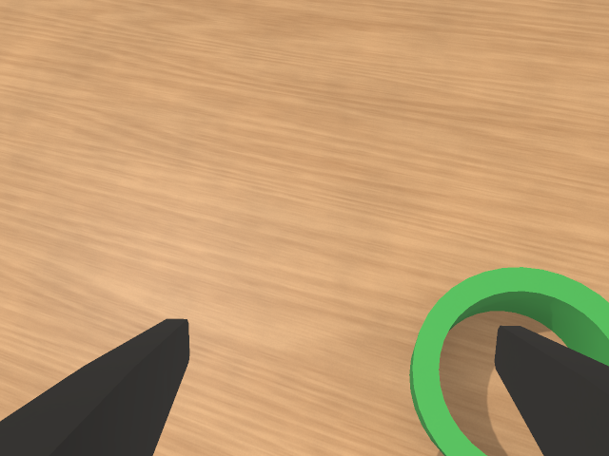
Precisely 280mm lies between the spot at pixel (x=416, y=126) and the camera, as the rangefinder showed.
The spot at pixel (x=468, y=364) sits 230mm from the camera.
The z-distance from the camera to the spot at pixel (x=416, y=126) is 280mm.
